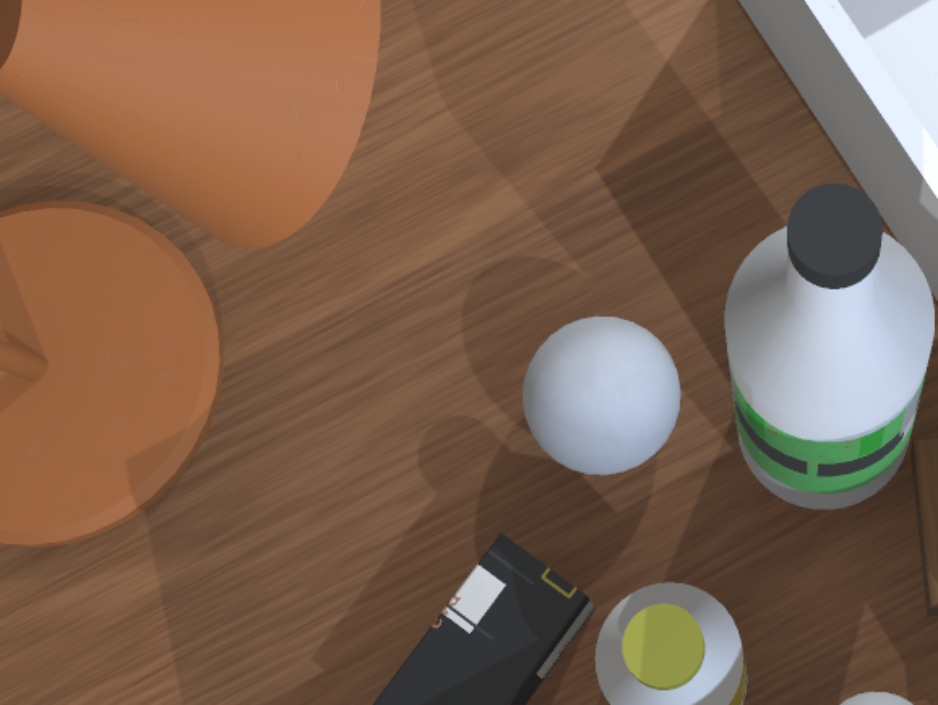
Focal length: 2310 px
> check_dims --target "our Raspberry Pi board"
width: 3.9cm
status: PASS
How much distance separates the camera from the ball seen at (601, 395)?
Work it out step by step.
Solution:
True size ~ 6.5 cm
Opposite edges: (523, 395), (679, 395)
Size in the image = 679 - 523 = 156 px
Depth = focal length * true size / size in the image = 2310 * 6.5 / 156 = 96.2 cm
